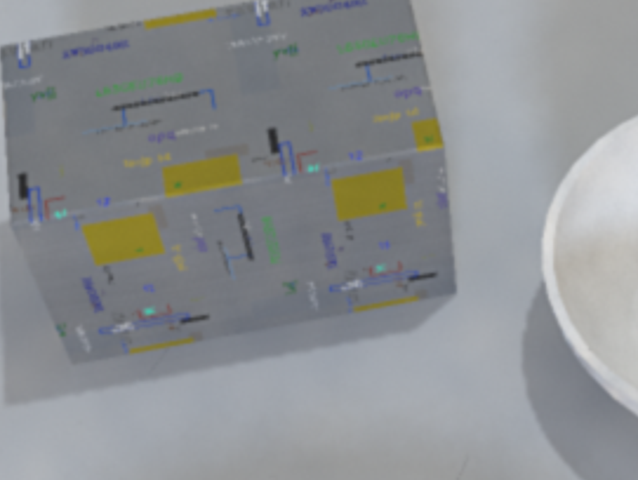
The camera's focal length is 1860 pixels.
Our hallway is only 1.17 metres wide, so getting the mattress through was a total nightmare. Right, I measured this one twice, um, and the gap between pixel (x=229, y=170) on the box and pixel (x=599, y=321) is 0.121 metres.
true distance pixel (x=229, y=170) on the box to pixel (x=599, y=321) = 0.121 metres
